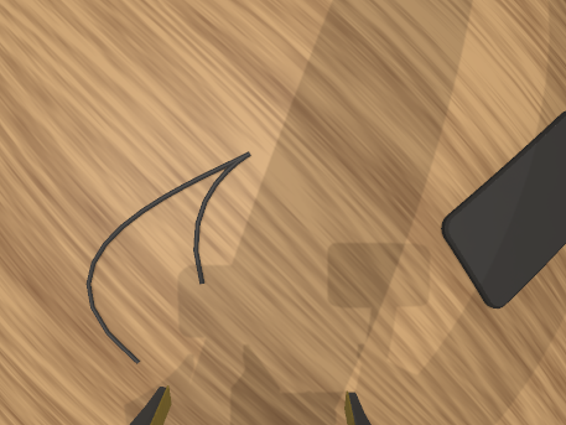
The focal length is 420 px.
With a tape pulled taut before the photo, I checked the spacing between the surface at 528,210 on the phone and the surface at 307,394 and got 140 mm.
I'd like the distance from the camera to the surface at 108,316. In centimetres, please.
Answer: 17.4 centimetres
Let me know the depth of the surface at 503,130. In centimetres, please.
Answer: 19 centimetres
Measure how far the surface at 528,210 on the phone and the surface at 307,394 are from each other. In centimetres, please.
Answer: 14 centimetres
